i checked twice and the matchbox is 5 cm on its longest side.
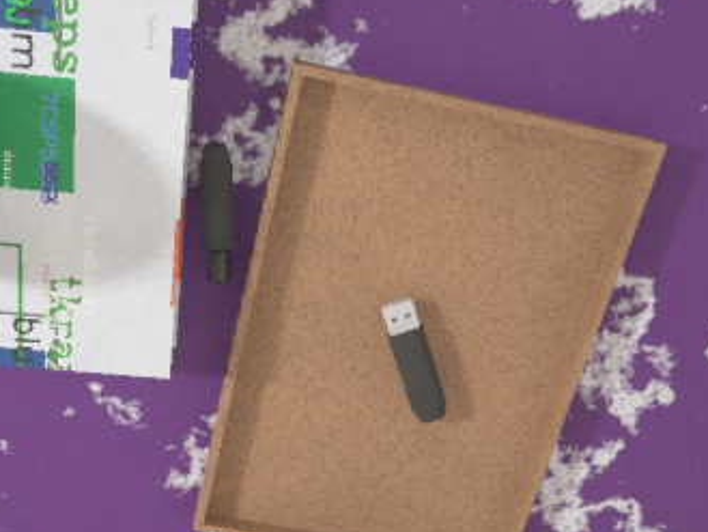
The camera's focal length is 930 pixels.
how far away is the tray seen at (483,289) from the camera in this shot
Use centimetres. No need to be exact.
It's roughly 37 cm from the lens.
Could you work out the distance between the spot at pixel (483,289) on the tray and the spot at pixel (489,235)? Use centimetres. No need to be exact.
approx 2 cm
